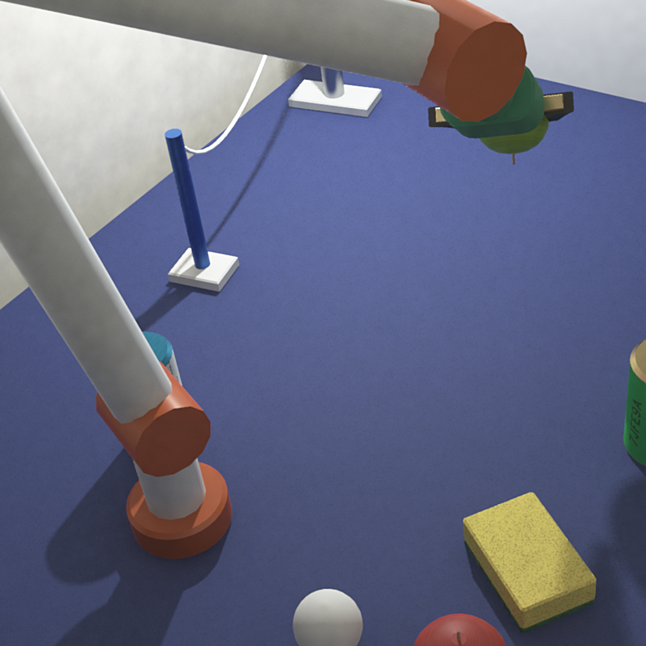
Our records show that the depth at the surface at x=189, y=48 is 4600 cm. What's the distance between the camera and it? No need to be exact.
Roughly 157 cm. The 4600 cm figure must have the wrong number or unit.
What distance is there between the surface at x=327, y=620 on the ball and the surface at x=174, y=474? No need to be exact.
Just about 19 cm.
